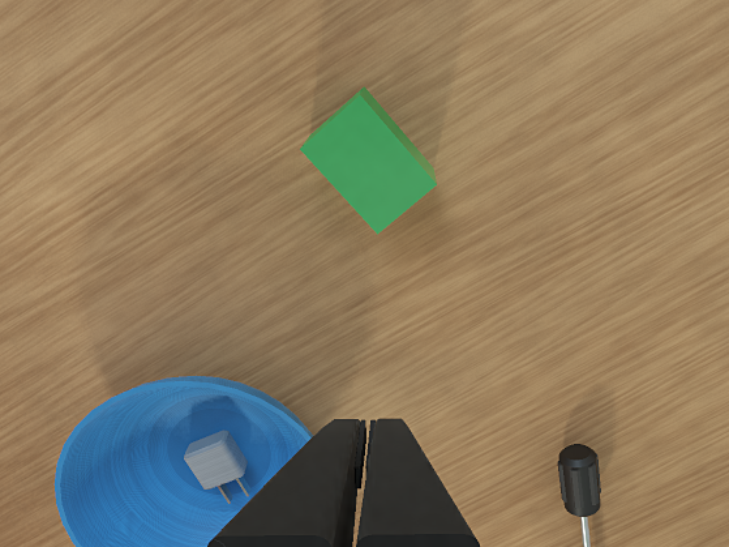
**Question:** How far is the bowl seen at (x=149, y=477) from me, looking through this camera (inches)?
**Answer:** 17.3

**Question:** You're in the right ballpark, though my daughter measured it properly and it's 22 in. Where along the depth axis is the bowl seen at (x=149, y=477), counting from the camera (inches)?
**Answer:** 22

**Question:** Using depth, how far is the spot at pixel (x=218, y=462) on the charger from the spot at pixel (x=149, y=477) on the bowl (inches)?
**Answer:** 2.6

